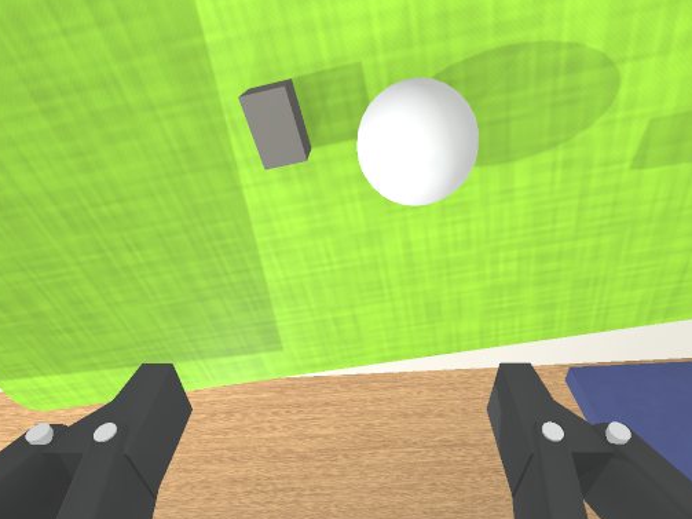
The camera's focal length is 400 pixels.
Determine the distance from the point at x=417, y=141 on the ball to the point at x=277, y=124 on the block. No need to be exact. 6 cm
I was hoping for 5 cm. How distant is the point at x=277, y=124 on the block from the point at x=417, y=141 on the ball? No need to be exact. 6 cm
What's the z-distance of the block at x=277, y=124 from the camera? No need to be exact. 17 cm
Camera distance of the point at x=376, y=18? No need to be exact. 16 cm
